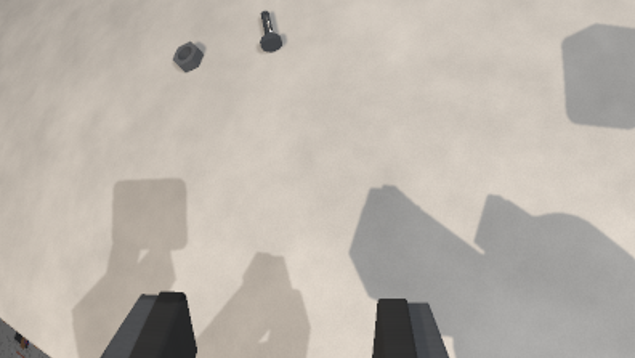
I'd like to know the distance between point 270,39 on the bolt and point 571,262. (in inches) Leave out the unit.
7.4
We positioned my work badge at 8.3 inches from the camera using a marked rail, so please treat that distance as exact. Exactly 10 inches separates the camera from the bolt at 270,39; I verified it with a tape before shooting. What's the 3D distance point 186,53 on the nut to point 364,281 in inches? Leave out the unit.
7.1
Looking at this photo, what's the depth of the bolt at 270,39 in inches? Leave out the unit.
10
